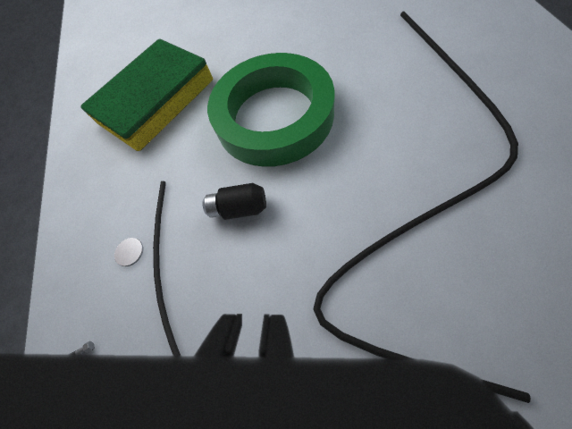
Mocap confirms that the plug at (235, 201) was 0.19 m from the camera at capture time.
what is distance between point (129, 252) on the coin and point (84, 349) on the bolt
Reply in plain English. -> It comes to 0.065 m.
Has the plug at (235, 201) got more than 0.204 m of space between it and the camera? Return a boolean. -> False
